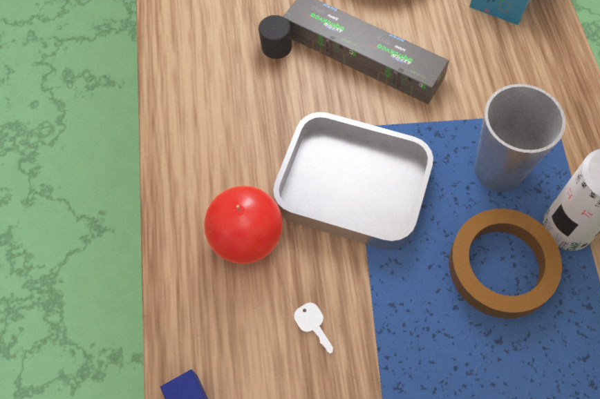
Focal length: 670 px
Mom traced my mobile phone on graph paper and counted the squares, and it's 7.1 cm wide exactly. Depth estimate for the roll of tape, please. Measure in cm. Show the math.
Physical size ~ 10.7 cm
Opposite edges: (454, 238), (555, 289)
Size in the image = sqrt((555 - 454)**2 + (289 - 238)**2) = 113 px
Depth = focal length * physical size / size in the image = 670 * 10.7 / 113 = 63.4 cm
